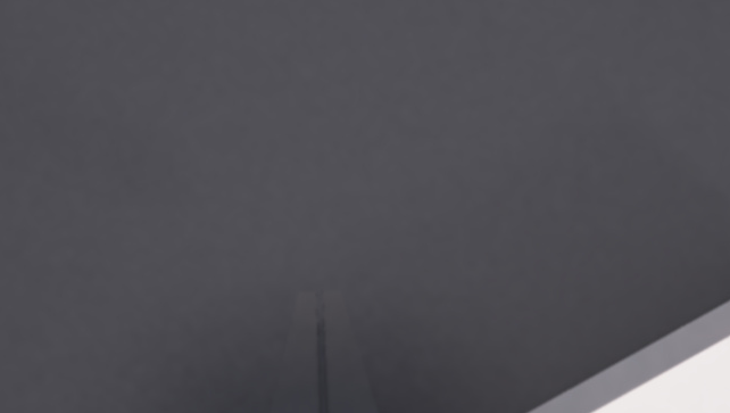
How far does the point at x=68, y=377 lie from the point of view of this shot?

About 12.8 centimeters.

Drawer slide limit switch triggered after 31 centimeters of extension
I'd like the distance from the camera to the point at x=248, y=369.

I'd say 12.8 centimeters.

